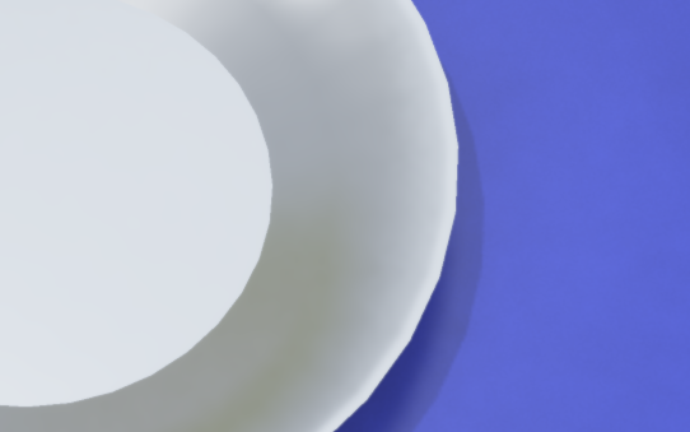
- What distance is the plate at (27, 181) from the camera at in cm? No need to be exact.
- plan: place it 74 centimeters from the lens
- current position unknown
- The z-distance from the camera to the plate at (27, 181) is 65 centimeters.
